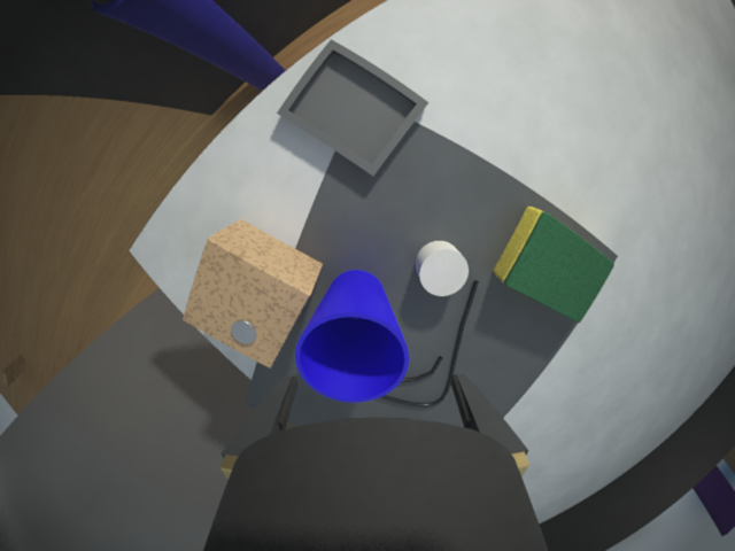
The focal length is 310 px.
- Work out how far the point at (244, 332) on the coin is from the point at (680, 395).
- around 83.5cm
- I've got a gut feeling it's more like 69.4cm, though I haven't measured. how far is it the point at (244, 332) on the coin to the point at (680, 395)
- around 83.5cm
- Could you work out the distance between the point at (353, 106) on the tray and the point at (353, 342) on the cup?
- around 19.8cm
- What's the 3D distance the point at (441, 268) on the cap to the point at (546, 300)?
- around 10.9cm
